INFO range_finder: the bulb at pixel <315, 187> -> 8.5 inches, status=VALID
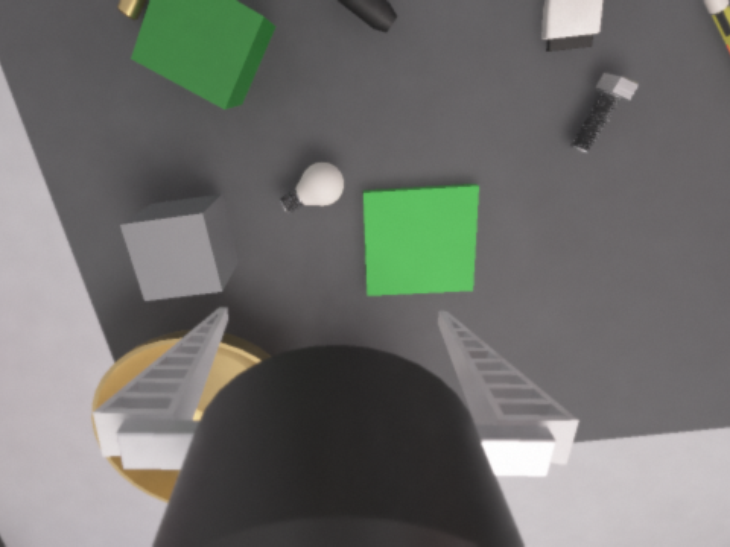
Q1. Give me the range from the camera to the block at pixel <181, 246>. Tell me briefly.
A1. That's 8.1 inches.

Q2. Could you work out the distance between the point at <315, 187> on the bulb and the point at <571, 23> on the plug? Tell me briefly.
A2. 5.1 inches

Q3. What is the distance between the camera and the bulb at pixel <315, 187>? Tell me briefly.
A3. 8.5 inches, going by the figure you gave.

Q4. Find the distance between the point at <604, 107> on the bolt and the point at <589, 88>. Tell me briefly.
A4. I get 0.5 inches.

